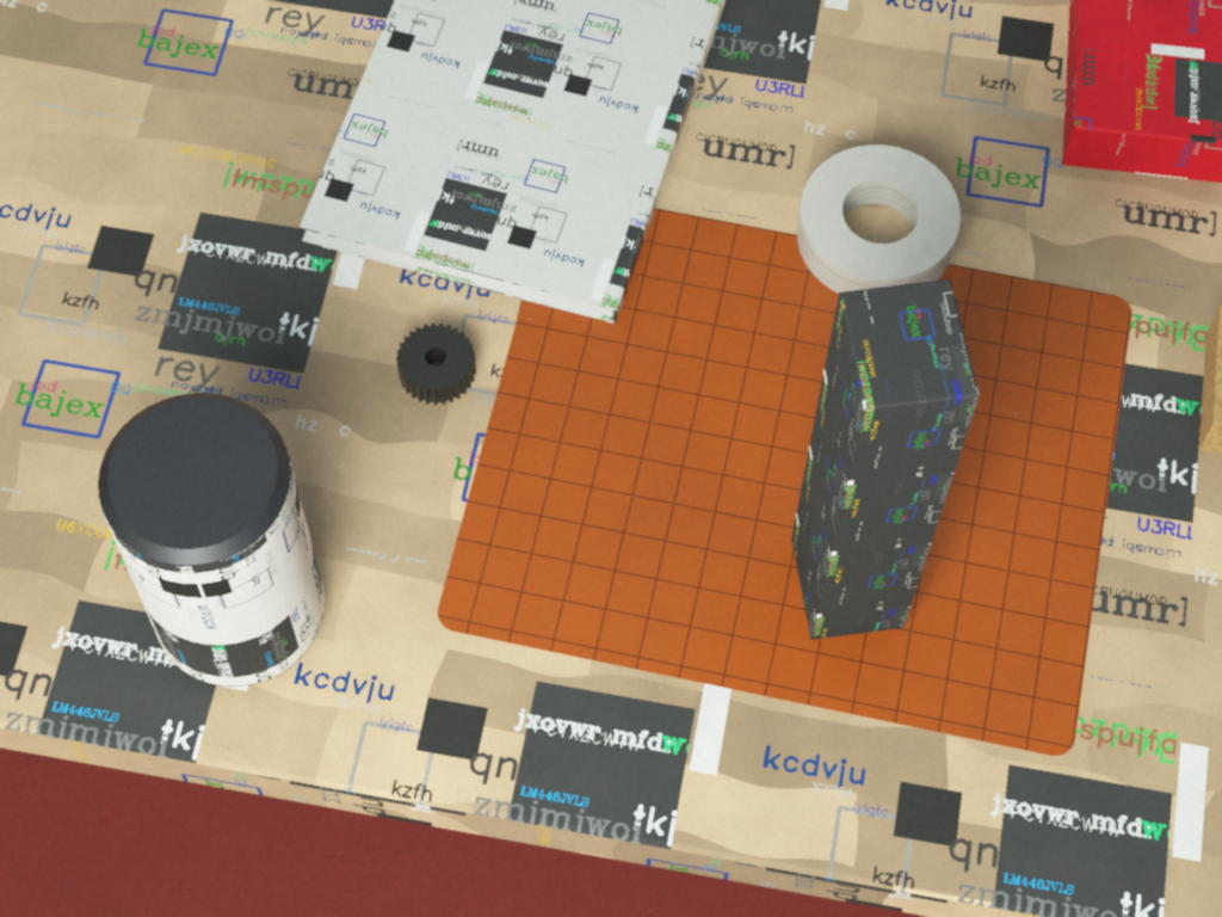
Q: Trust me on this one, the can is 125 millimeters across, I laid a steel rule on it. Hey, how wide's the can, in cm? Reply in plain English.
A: 12.5 centimetres
